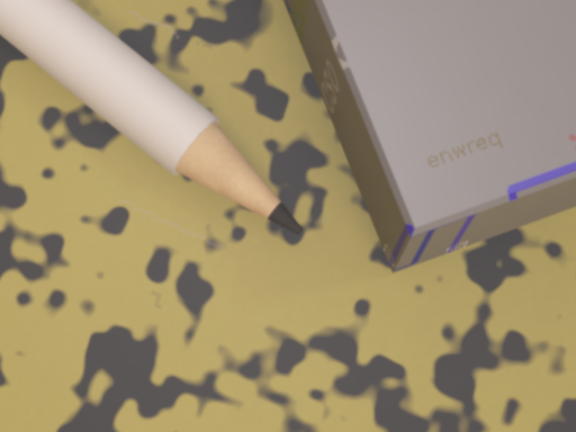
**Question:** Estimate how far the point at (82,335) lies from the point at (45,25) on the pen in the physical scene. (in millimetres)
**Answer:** Approx. 45 millimeters.

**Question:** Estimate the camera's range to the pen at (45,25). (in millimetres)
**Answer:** Approx. 266 millimeters.

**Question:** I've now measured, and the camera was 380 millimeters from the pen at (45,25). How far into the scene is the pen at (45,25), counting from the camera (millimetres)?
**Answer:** 380 millimeters.

